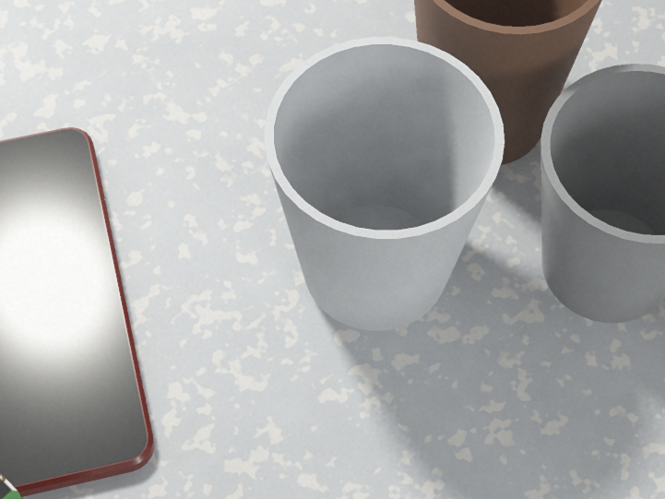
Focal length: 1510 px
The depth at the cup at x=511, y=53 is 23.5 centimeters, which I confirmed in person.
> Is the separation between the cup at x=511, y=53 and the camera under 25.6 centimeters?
Yes.
